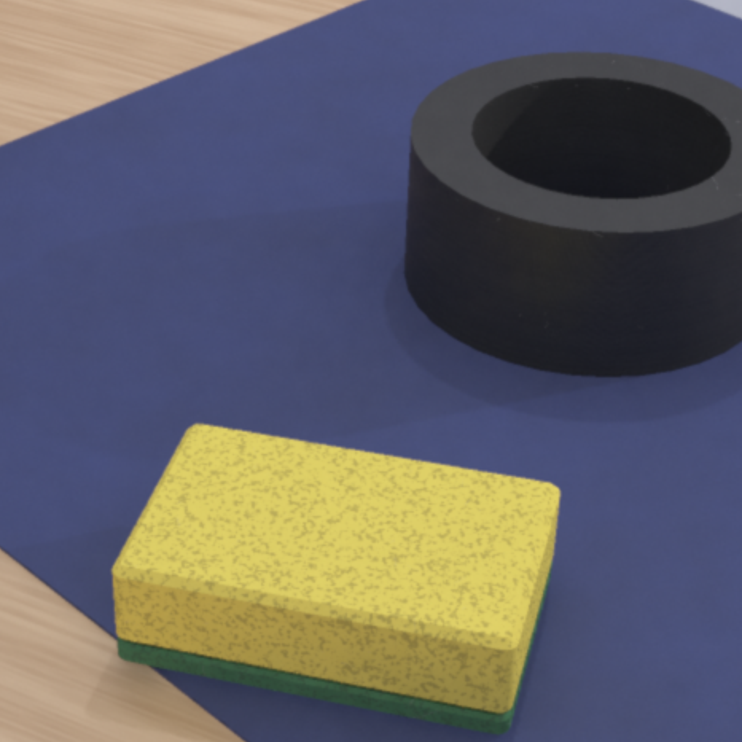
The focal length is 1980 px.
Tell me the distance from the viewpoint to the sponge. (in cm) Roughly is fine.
Approx. 45 cm.
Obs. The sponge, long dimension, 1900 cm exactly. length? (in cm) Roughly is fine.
1900 cm can't be right. It looks like about 10 cm.
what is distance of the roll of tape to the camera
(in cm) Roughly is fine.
Approx. 54 cm.
